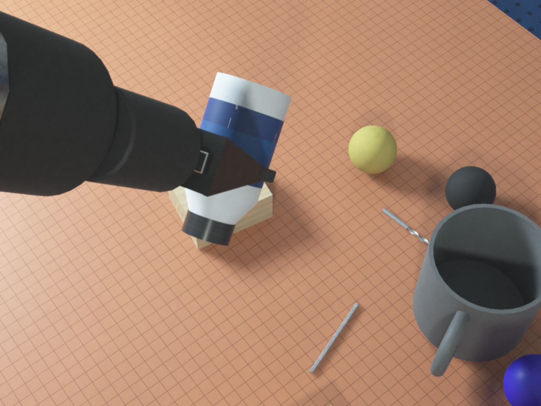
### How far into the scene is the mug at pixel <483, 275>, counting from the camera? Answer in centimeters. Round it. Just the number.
63

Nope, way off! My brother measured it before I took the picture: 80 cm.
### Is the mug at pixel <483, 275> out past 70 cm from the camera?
Yes.

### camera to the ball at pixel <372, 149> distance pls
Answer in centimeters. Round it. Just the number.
84

